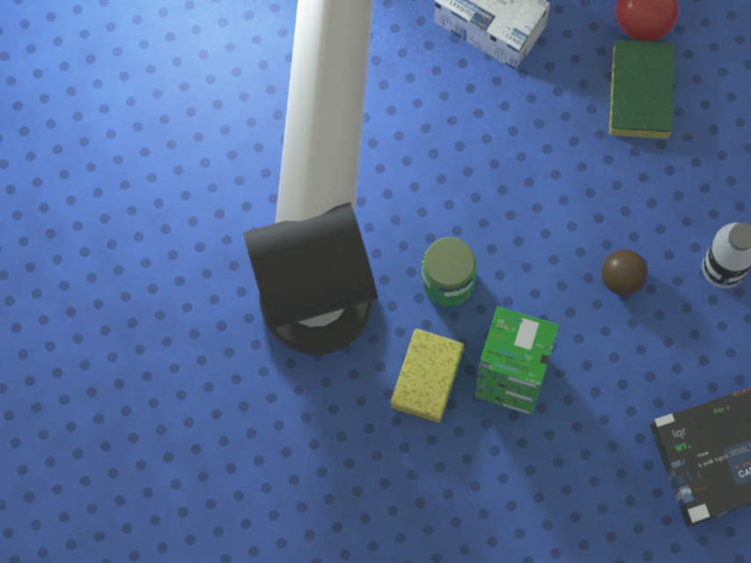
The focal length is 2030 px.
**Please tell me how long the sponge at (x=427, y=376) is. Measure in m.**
0.1 metres

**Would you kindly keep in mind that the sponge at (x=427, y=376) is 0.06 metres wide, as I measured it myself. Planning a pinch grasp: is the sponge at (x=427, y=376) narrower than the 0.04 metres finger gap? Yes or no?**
no

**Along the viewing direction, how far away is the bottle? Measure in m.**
2.25 metres

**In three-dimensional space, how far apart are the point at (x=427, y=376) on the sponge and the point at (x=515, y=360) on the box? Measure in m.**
0.18 metres

